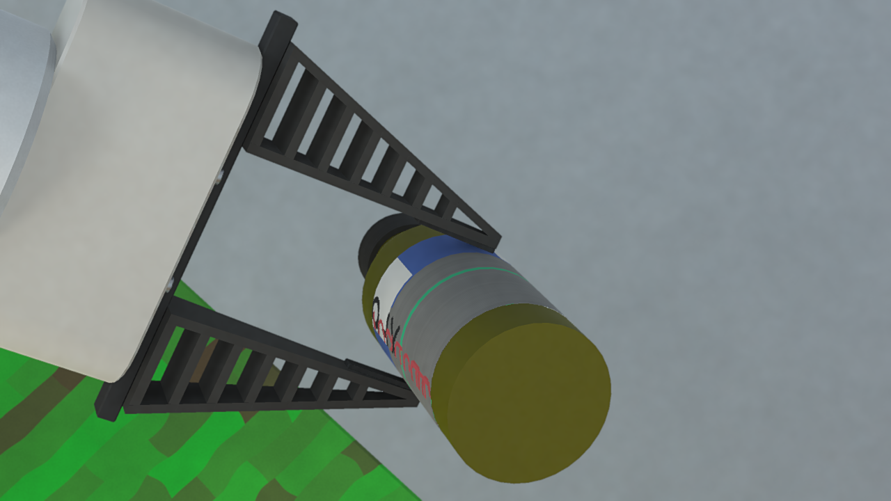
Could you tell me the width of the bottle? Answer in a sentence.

That'd be about 4.6 centimeters.

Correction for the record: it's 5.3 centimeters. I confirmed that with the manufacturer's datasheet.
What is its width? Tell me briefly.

Using the given value, 5.3 centimeters.

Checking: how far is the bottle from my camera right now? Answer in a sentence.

That's 46.6 centimeters.

